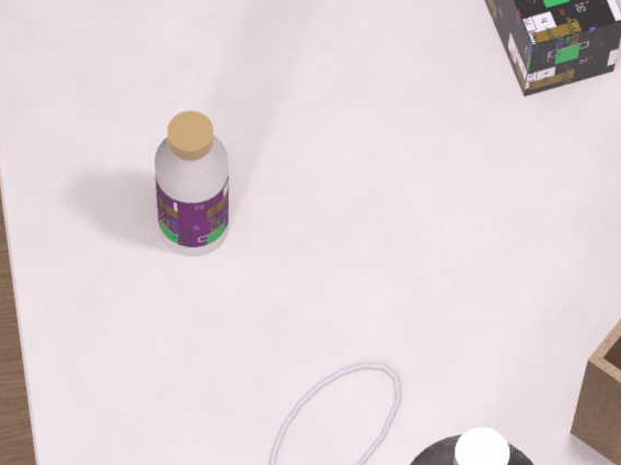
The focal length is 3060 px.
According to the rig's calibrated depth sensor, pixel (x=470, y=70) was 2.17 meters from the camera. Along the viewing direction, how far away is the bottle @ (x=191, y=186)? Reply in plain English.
2.01 meters from the camera.
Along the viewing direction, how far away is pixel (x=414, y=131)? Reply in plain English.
The depth is 2.15 meters.
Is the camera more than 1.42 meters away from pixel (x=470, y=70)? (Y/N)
Y
